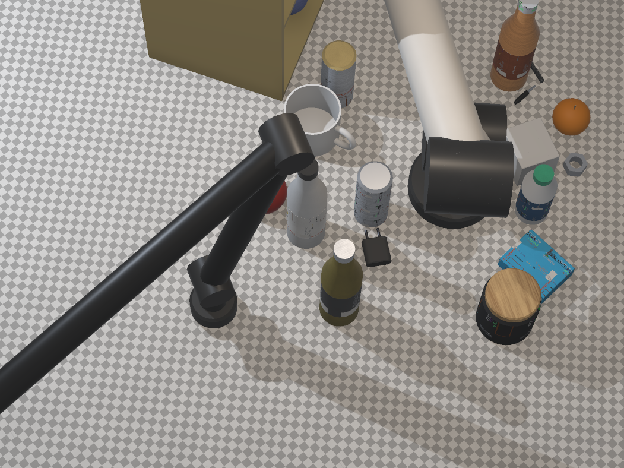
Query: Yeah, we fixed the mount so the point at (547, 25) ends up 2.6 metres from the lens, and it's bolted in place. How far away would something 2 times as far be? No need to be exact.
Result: 5.2 metres
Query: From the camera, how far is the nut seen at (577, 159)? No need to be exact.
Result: Approximately 2.5 metres
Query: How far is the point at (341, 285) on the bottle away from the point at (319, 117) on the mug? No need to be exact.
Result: Approximately 0.4 metres
